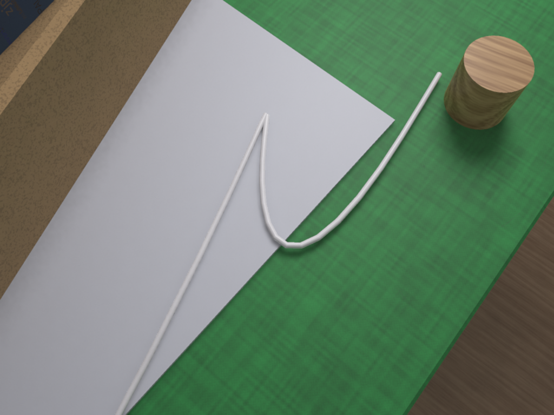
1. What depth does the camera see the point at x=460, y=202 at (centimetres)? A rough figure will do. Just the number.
28
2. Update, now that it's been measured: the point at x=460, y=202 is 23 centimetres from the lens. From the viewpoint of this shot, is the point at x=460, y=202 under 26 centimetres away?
yep
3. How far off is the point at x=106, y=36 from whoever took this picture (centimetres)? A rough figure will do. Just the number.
21
